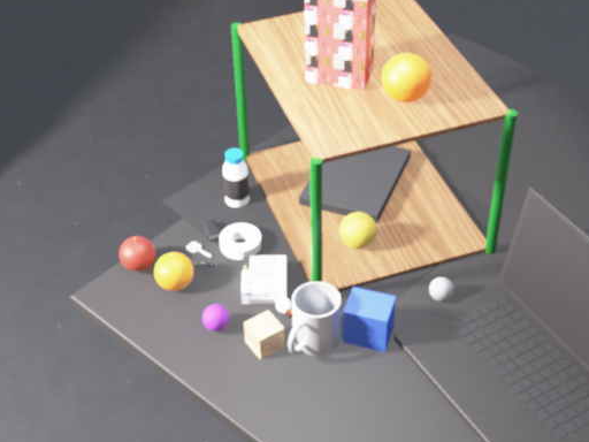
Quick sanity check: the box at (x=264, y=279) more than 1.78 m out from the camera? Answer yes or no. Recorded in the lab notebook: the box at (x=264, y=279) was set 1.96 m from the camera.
Yes.
